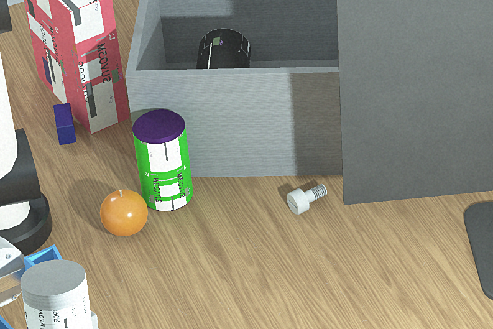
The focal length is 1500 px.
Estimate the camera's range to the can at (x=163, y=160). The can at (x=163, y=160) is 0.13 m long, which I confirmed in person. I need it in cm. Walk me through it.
Physical size ≈ 13.0 cm, as given
Endpoints: (156, 110), (170, 211)
Size in pixels = √((170 - 156)² + (211 - 110)²) = 102 px
Depth = focal length × physical size / size in pixels = 1500 × 13.0 / 102 = 191.2 cm
